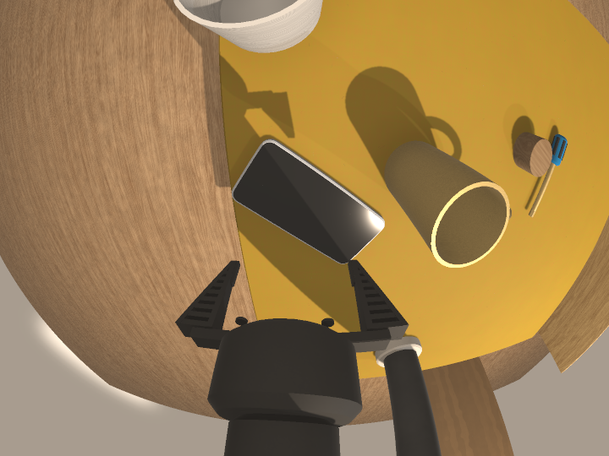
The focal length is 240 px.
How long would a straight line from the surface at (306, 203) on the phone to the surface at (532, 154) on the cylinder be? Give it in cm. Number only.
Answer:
25.8
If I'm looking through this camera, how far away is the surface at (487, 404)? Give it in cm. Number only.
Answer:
80.7
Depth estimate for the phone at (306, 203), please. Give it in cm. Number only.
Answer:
23.3
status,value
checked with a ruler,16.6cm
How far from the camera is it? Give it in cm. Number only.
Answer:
16.6
